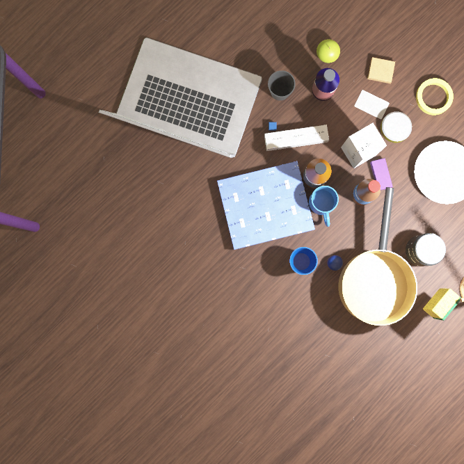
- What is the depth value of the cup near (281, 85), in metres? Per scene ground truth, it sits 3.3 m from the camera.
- It's 3.3 m away.
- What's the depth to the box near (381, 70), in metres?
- The camera is 3.29 m from the box near (381, 70).
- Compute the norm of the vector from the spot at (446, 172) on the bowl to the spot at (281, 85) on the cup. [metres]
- 0.7 m
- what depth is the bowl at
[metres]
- The camera is 3.26 m from the bowl.
